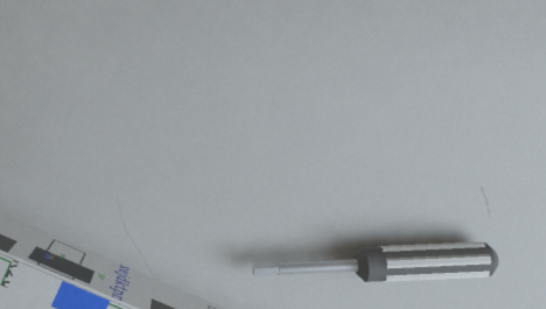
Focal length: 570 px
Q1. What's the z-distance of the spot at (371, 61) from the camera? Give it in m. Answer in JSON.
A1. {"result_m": 0.229}

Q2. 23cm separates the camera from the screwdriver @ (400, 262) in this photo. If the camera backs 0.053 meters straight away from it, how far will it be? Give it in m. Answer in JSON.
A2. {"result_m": 0.283}

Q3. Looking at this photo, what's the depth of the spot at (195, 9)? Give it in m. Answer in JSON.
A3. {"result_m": 0.214}

